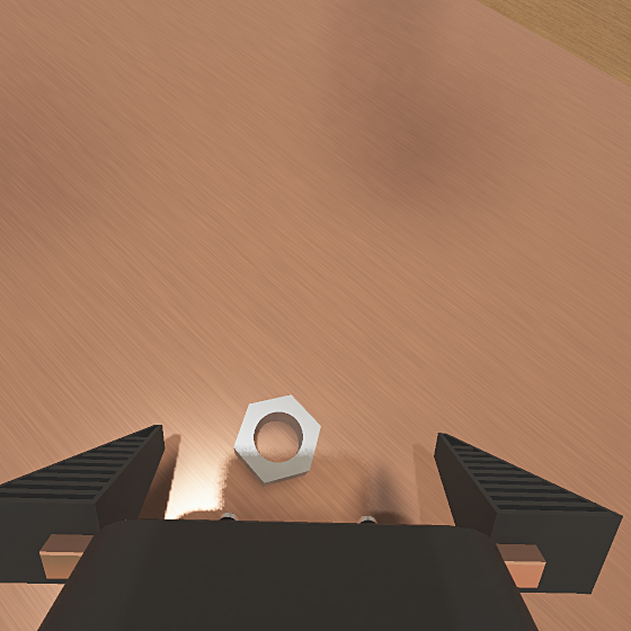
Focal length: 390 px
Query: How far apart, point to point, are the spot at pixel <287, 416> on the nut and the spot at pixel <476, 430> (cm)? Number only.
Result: 9.6
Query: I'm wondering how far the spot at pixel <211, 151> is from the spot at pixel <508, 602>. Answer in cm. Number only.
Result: 26.7
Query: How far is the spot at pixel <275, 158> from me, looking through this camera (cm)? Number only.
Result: 26.4
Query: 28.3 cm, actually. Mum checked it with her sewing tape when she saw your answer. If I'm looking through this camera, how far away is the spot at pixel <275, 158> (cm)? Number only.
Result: 28.3
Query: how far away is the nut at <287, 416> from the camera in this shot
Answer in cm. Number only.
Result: 18.3
